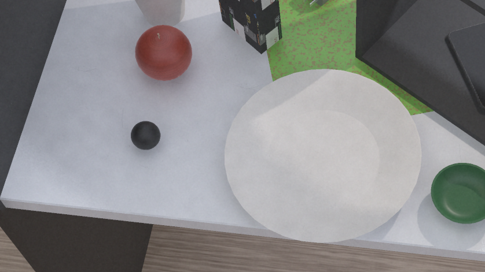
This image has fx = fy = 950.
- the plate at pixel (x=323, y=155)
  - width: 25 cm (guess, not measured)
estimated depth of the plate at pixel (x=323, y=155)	132 cm
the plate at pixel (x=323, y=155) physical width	27 cm
